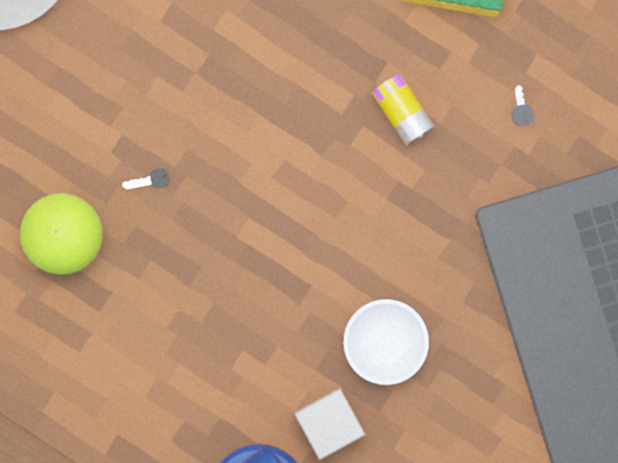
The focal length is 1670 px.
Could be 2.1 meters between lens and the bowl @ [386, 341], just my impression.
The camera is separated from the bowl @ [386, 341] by 1.61 meters.
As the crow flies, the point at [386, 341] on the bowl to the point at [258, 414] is 0.14 meters.
